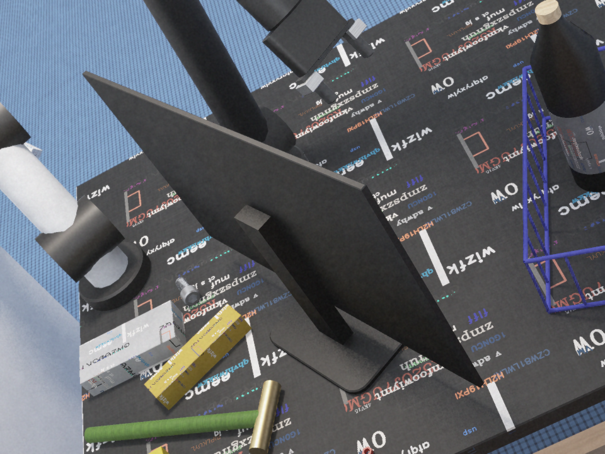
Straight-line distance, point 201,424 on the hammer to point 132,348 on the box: 0.22 m.
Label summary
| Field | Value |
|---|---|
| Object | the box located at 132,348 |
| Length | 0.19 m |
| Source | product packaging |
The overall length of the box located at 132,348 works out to 0.19 m.
